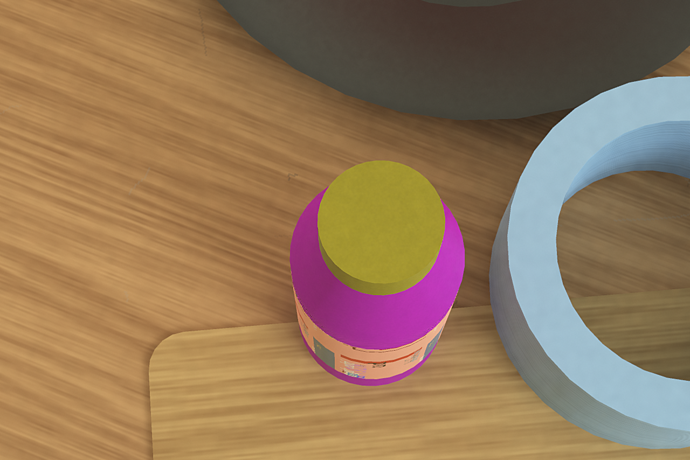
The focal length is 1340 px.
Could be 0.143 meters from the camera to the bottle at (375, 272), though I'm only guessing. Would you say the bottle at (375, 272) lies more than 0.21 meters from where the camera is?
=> Yes
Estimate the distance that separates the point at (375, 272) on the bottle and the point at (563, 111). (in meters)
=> Straight line: 0.153 meters.
